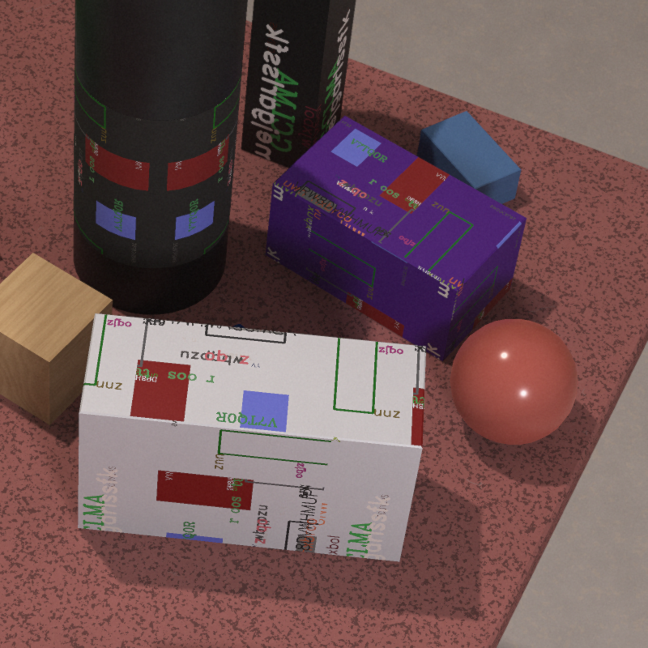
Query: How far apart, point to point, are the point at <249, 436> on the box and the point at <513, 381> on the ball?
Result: Approx. 0.159 m
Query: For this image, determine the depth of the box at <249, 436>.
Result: Approx. 1.127 m
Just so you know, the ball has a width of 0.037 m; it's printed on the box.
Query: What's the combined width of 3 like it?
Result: 0.111 m
